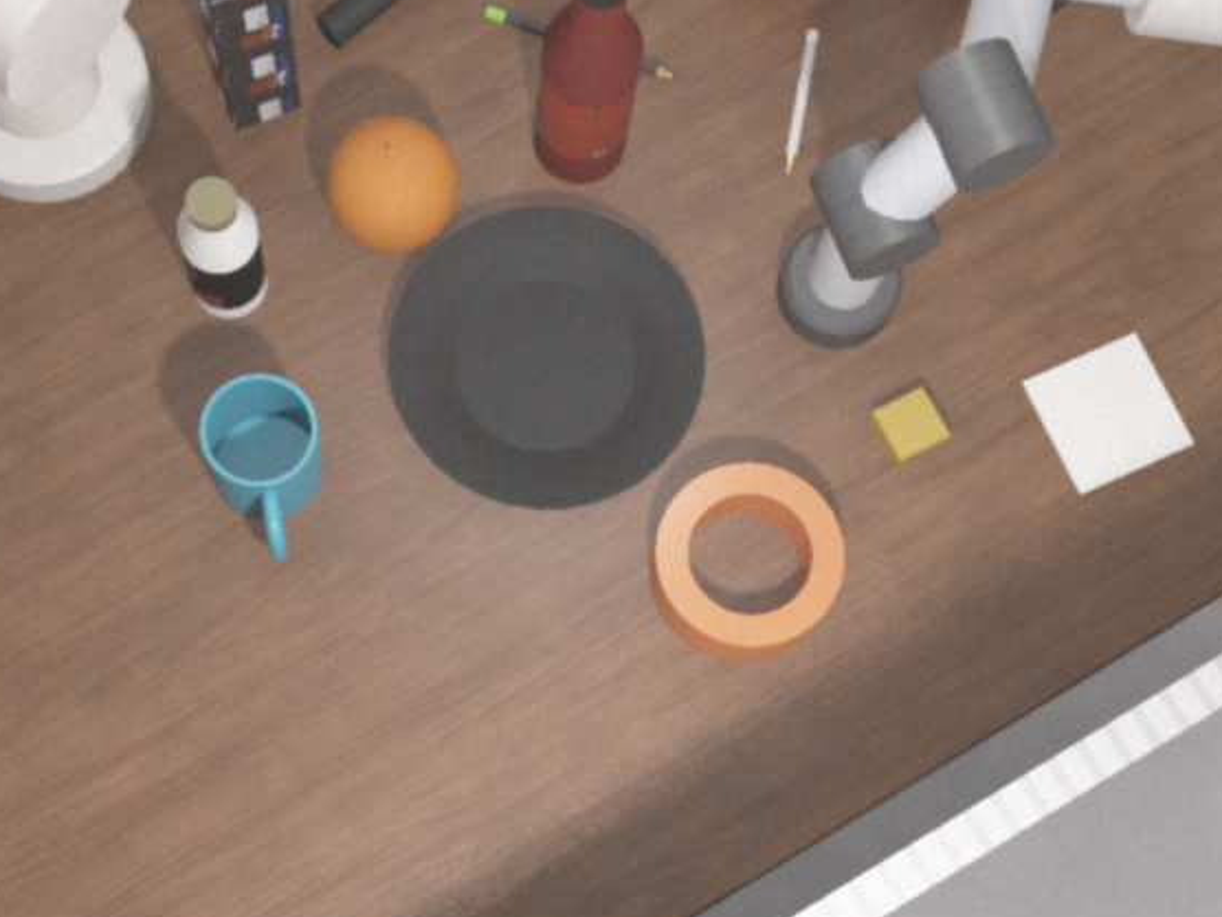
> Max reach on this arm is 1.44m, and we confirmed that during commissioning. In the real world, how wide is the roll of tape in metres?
0.11
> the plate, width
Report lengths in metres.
0.2
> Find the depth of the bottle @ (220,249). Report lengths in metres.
1.44
